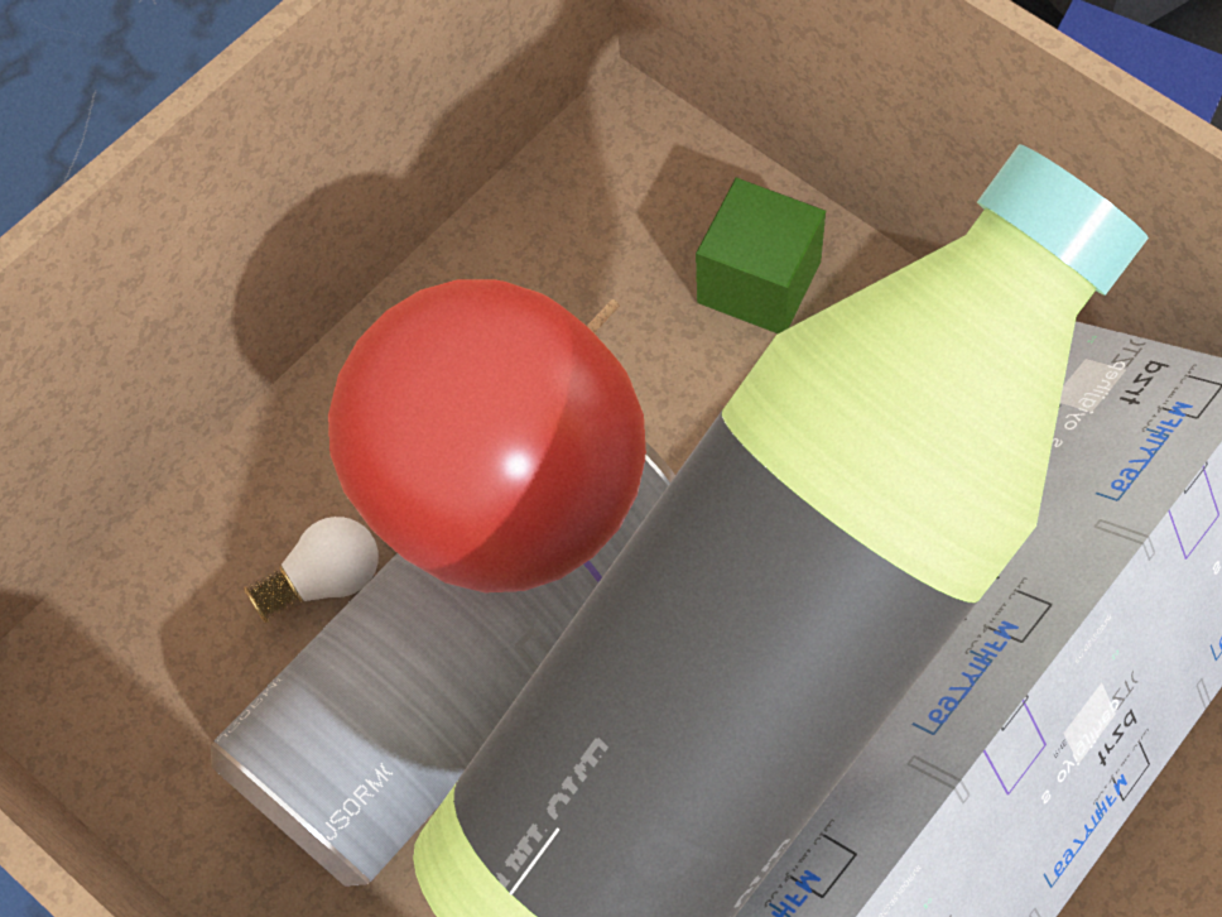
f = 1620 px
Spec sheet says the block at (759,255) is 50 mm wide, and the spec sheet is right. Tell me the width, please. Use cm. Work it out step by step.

True size ~ 5.0 cm (given)
Answer: 5.0 cm
